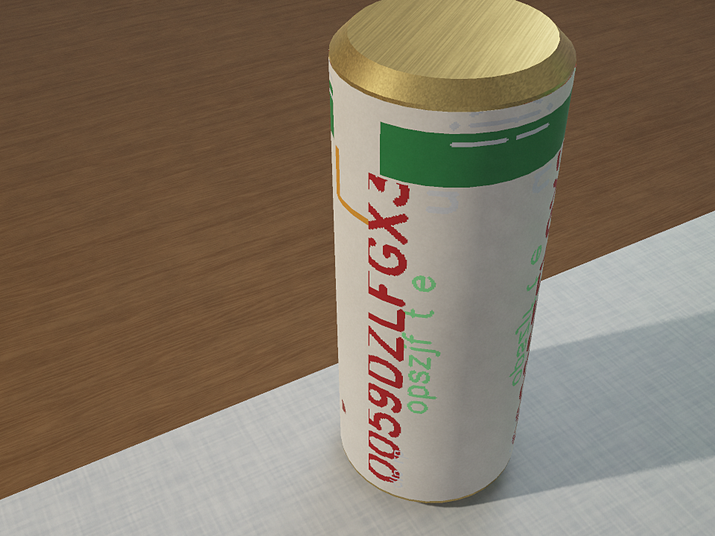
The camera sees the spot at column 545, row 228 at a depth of 20 centimeters.
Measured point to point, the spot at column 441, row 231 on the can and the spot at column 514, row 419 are 8.1 centimeters apart.
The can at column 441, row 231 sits 18.4 centimeters from the camera.
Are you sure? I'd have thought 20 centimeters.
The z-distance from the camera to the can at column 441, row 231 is 18.4 centimeters.
